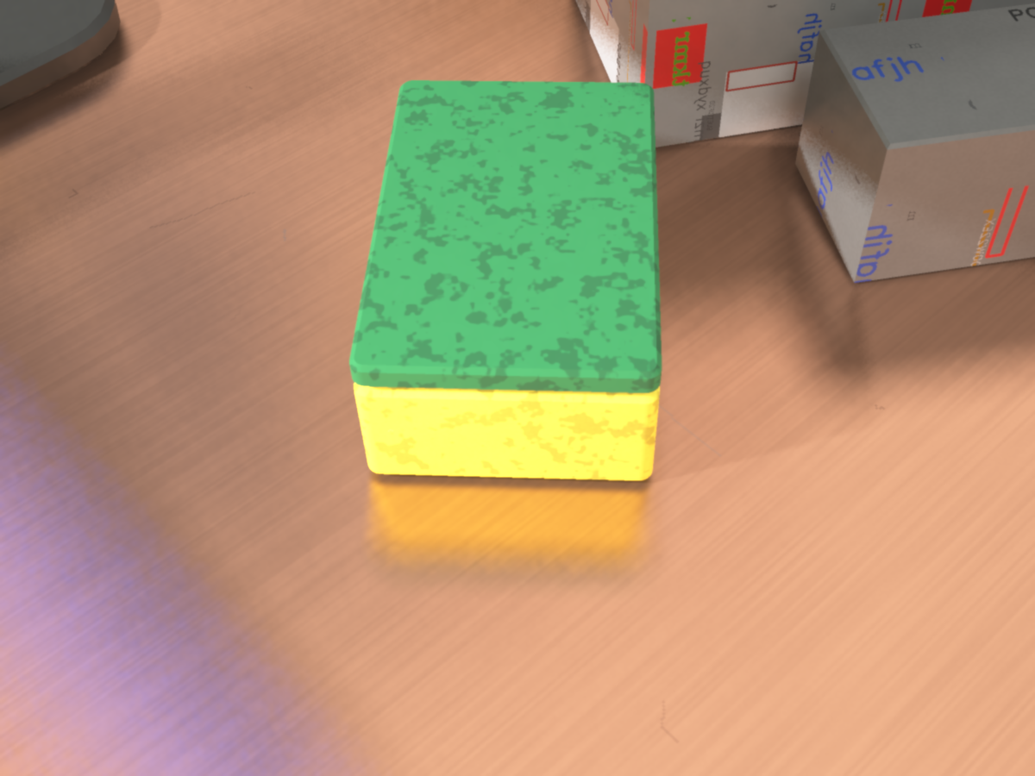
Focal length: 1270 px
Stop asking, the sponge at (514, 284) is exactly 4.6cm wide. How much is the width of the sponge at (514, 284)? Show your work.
Real size ≈ 4.6 cm, as given
So the width is 4.6 cm.
